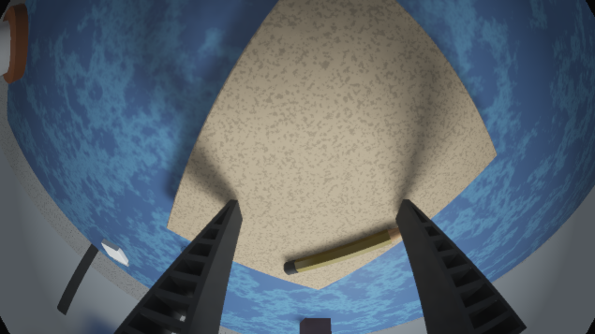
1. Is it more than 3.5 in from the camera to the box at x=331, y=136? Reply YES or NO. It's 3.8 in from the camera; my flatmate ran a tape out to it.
YES
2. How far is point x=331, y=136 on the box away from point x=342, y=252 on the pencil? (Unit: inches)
3.4 in
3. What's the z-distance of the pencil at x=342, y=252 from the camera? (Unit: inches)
5.4 in from the camera.
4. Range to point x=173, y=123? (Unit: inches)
4.7 in from the camera.
